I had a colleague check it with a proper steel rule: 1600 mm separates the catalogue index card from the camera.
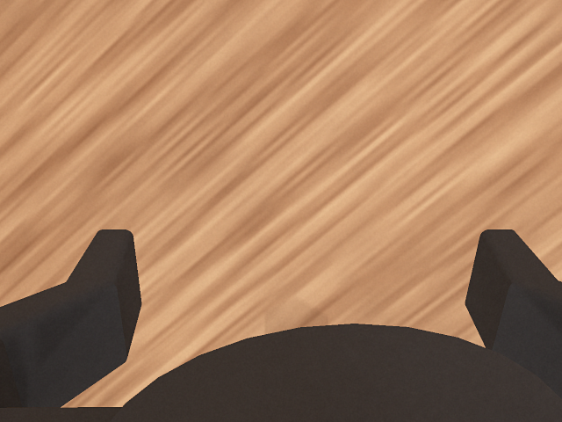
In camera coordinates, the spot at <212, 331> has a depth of 187 mm.
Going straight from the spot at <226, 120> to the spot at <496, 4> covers 83 mm.
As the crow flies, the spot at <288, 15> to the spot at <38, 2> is 80 mm.
